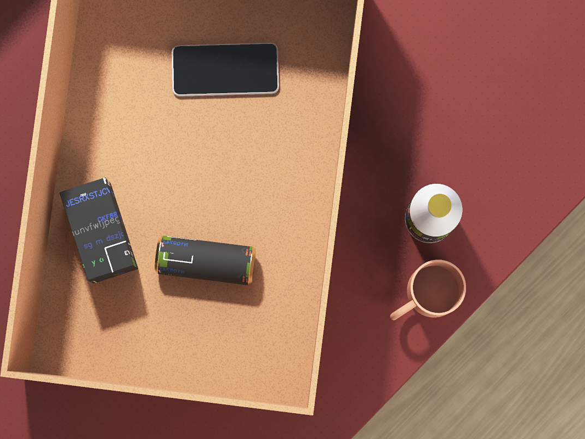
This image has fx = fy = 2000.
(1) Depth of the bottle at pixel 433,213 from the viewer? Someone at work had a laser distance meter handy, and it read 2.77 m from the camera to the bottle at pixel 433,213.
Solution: The answer is 2.77 m.
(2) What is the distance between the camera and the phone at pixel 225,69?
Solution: The depth is 3 m.
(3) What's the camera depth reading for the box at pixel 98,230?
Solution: That's 2.9 m.
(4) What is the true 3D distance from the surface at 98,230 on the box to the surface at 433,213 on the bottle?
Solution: Straight line: 0.5 m.
